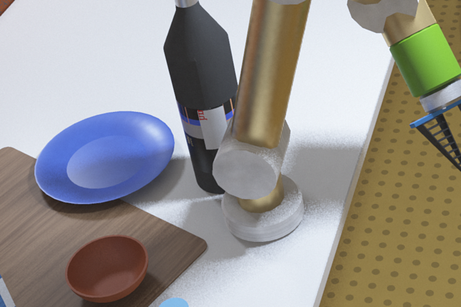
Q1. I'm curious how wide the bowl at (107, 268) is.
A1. 10.9 cm

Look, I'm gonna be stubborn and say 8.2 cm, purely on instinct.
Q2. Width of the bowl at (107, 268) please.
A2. 10.9 cm

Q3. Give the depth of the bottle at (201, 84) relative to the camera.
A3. 117.7 cm

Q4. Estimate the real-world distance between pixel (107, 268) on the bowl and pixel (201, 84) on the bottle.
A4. 27.9 cm

